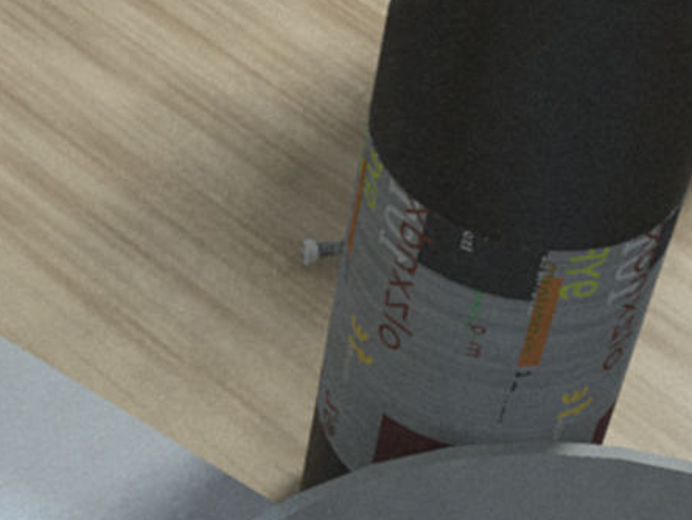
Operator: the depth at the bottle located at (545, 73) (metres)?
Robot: Its depth is about 0.315 meters.
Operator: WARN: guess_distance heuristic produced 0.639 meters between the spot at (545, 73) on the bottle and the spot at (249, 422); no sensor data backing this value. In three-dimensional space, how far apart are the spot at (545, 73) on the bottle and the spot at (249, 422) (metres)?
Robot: 0.162 meters or so.
